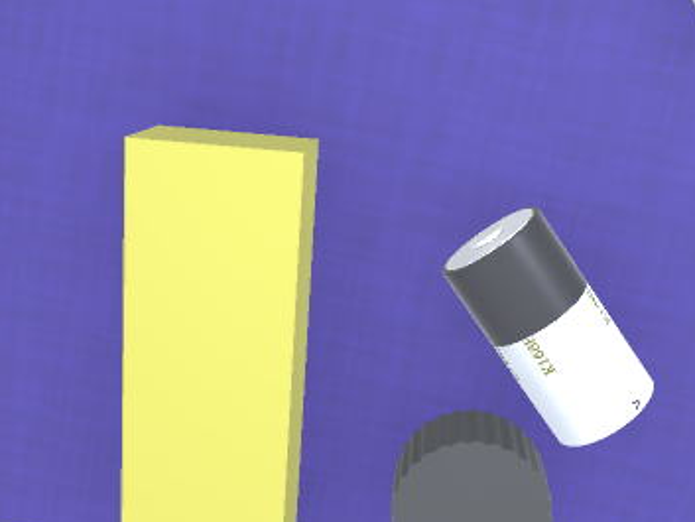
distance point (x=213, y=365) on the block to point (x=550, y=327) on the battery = 74 mm
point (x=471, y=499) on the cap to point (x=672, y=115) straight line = 101 mm
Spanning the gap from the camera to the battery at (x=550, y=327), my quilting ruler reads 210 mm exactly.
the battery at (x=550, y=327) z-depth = 210 mm
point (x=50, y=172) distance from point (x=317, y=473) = 99 mm
